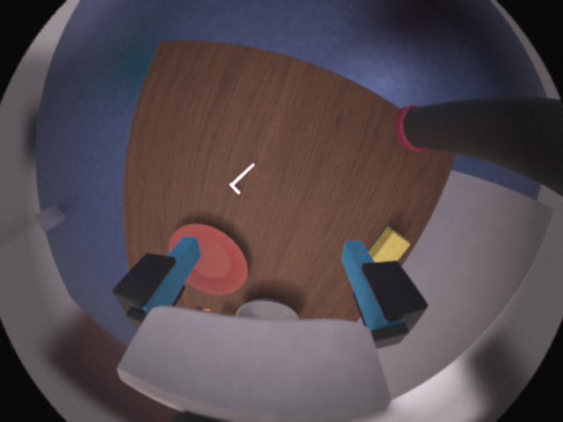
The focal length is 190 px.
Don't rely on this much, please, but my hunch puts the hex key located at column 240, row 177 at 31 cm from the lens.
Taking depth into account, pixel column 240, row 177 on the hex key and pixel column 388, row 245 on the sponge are 30.7 cm apart.
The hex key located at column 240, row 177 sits 31.7 cm from the camera.
